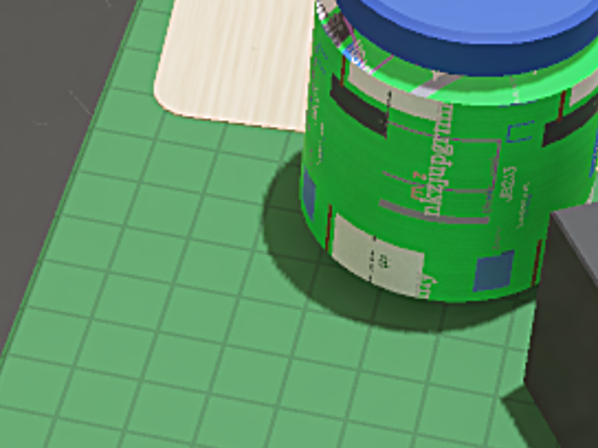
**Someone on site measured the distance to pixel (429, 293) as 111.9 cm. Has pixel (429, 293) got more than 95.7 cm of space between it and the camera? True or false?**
true

